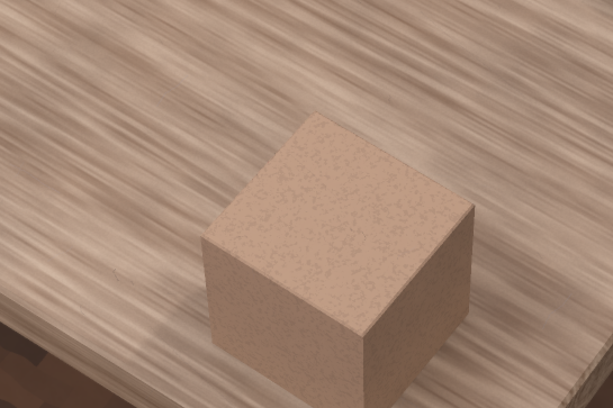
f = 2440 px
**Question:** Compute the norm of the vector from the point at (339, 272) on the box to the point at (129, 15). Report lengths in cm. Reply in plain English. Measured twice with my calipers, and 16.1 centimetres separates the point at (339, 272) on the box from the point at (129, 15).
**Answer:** The vector from the point at (339, 272) on the box to the point at (129, 15) has a length of 16.1 centimetres.

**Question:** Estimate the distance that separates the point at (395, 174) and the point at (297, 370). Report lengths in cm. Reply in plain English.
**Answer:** The vector from the point at (395, 174) to the point at (297, 370) has a length of 6.3 centimetres.

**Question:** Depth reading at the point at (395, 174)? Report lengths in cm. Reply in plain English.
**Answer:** The point at (395, 174) is at a depth of 67 centimetres.

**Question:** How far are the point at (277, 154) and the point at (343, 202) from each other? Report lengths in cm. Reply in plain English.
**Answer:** A string stretched from the point at (277, 154) to the point at (343, 202) would measure 2.5 centimetres.

